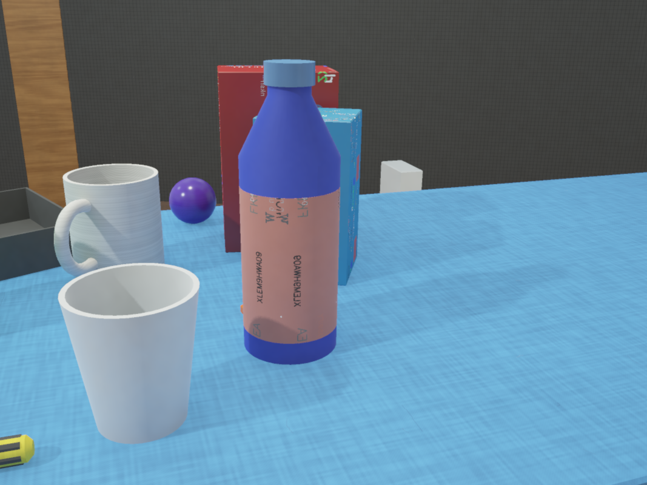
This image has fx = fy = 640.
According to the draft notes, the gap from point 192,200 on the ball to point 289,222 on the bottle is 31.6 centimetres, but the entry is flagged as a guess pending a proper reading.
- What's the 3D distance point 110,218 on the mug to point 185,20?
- 351.7 centimetres
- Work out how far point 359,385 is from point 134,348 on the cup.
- 14.2 centimetres
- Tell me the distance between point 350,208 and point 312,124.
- 14.8 centimetres
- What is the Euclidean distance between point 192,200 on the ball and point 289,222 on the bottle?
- 29 centimetres
